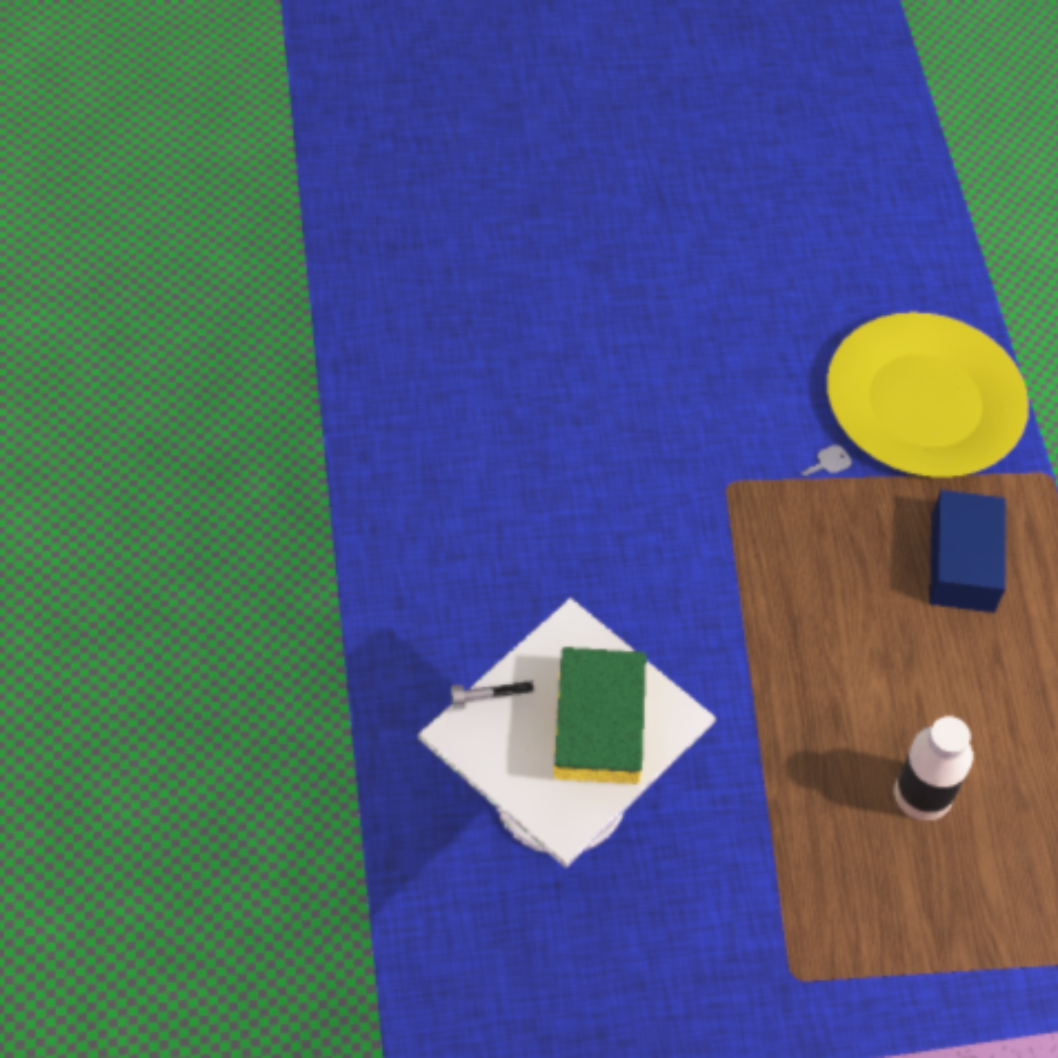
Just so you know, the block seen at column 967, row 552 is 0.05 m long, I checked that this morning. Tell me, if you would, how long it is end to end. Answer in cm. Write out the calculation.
Real size: about 5.0 cm, as given
Answer: 5.0 cm
